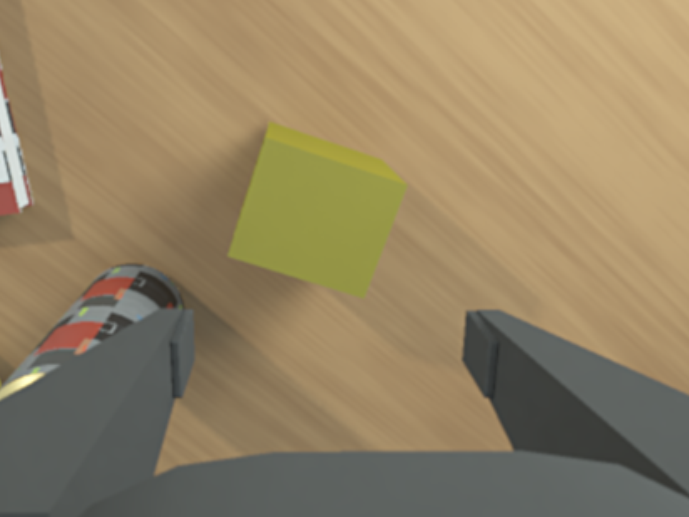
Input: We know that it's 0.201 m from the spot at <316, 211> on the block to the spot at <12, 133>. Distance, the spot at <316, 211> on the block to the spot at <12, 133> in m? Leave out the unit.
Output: 0.201
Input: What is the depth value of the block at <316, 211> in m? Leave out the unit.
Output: 0.32
